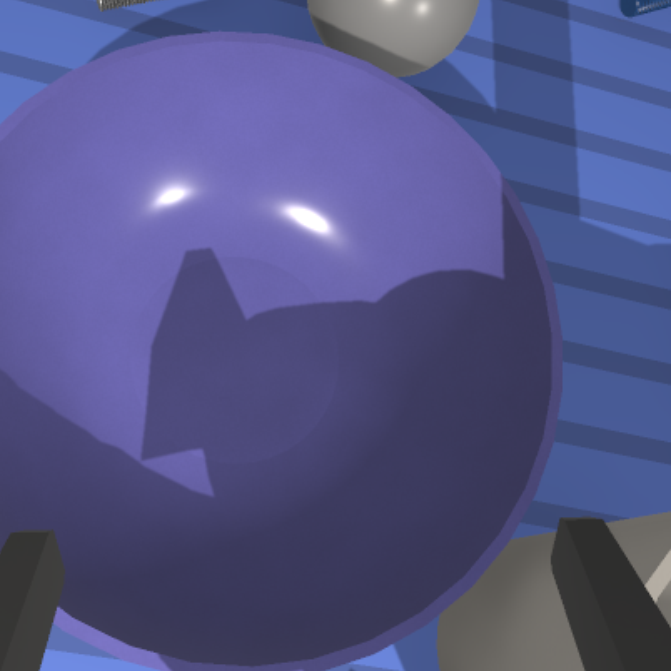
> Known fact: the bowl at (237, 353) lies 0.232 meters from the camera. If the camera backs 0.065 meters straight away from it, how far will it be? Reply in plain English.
That would be 0.297 meters.
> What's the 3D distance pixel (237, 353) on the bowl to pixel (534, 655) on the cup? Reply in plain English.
0.116 meters
